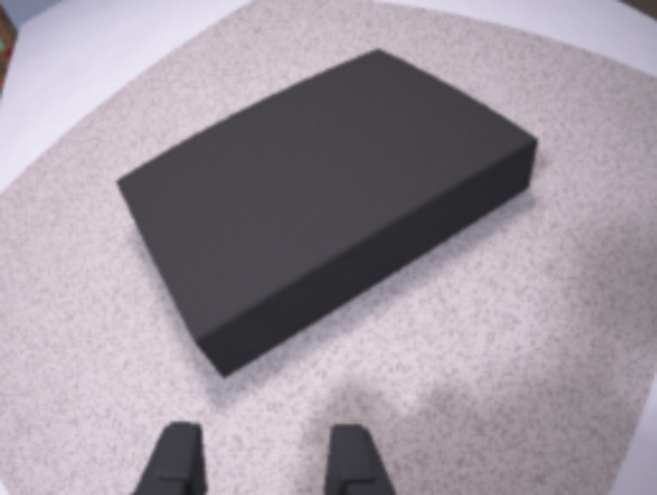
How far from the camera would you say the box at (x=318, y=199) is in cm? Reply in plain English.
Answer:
Relative to the camera, the box at (x=318, y=199) sits at a depth of 15.4 cm.
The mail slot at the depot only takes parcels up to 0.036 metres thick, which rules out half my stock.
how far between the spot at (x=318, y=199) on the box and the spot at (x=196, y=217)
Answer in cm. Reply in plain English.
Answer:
Between the spot at (x=318, y=199) on the box and the spot at (x=196, y=217), the distance is 4.3 cm.
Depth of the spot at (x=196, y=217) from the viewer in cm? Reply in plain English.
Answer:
The range from the camera to the spot at (x=196, y=217) is 15.9 cm.
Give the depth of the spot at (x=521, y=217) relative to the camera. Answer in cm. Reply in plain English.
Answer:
The distance between the lens and the spot at (x=521, y=217) is 17.3 cm.
